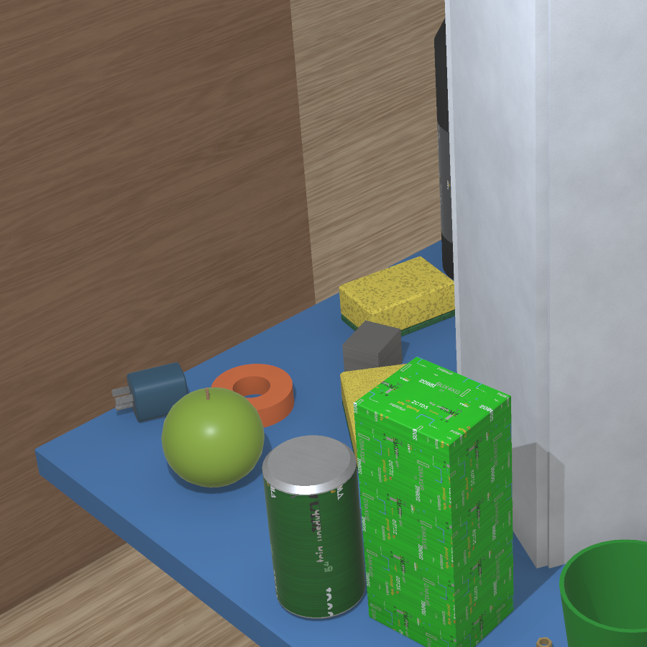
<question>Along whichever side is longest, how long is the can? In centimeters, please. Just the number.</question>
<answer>13.3</answer>
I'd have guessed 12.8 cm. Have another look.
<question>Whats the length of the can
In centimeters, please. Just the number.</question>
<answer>13.3</answer>
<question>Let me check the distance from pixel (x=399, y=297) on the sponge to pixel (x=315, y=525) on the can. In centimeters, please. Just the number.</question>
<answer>38.5</answer>
